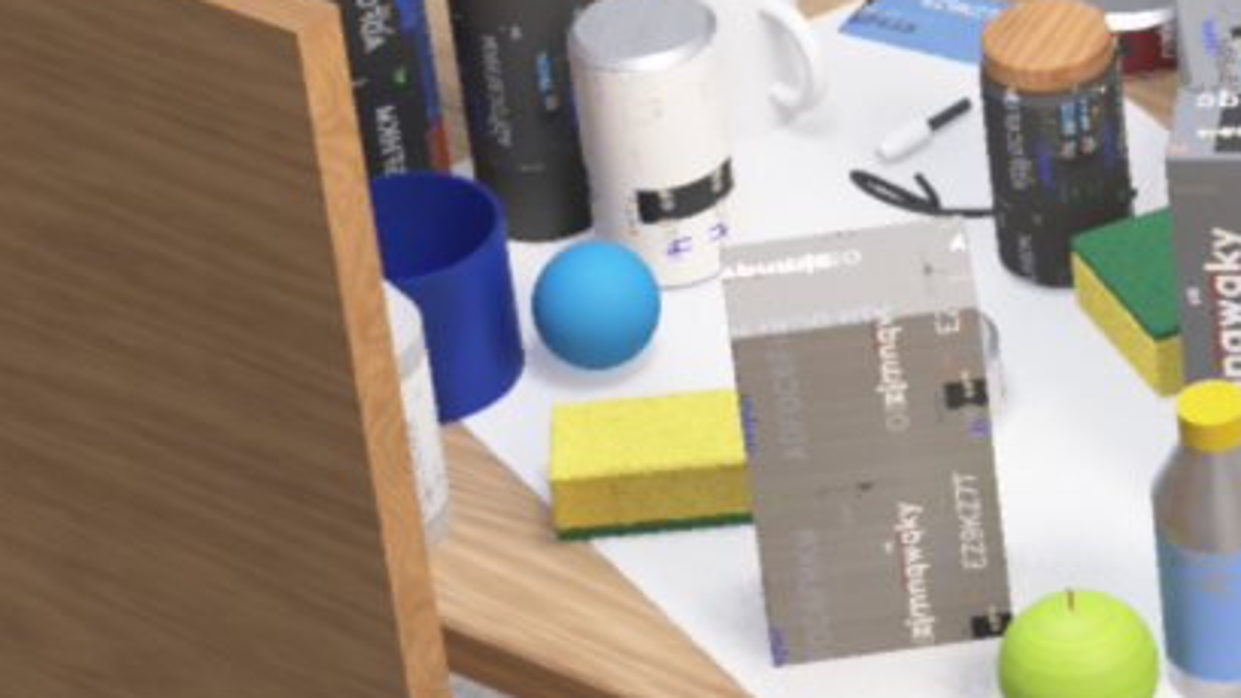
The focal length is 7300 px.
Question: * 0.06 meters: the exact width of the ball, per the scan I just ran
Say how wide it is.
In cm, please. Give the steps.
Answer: Physical size ≈ 6.0 cm, as given
No estimate is needed, so the answer is 6.0 cm.
